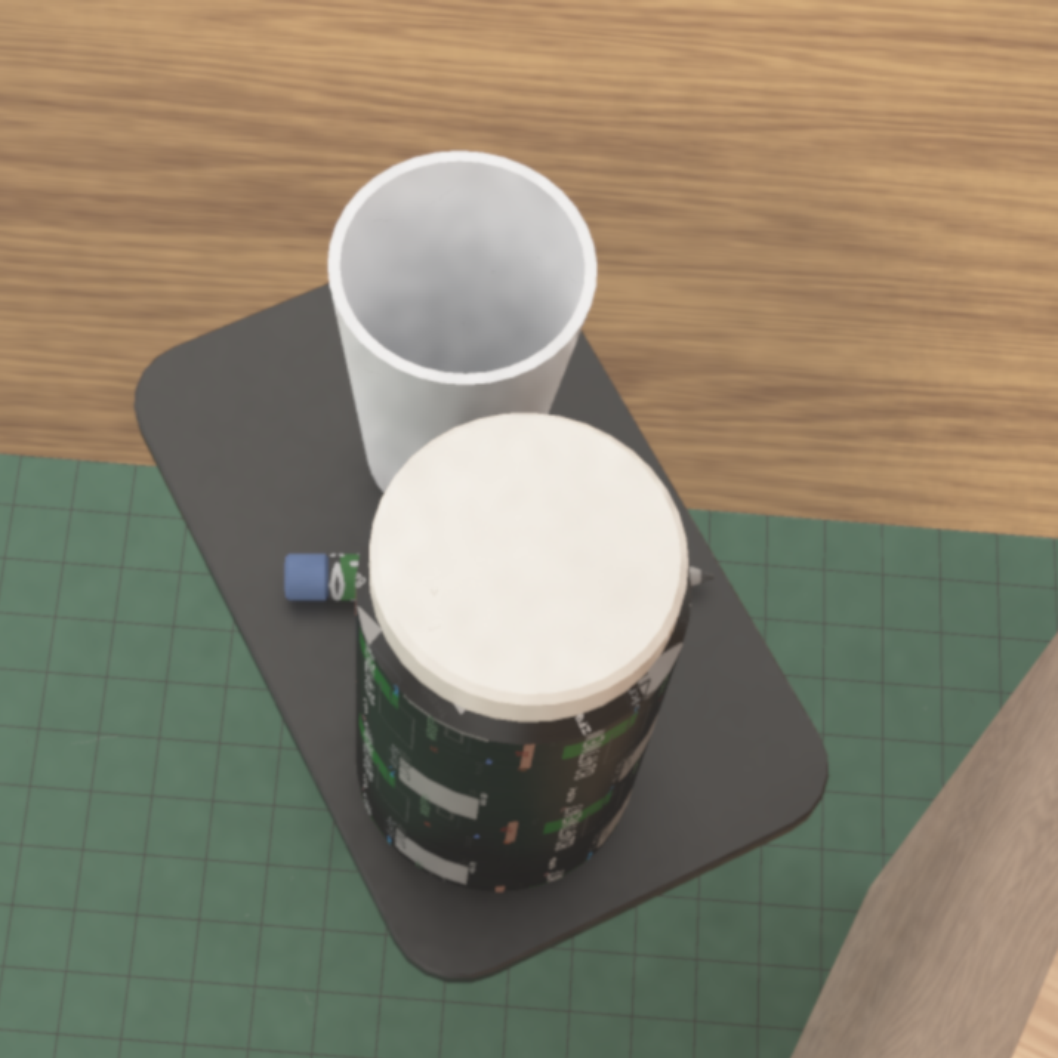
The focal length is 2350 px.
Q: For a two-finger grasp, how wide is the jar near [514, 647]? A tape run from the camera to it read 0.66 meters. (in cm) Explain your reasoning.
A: Distance from the camera = 66.0 cm (given)
Edge pixels: (356, 597), (660, 703)
Apparent size = sqrt((660 - 356)^2 + (703 - 597)^2) = 322 px
True size = distance from the camera * apparent size / focal length = 66.0 * 322 / 2350 = 9.0 cm
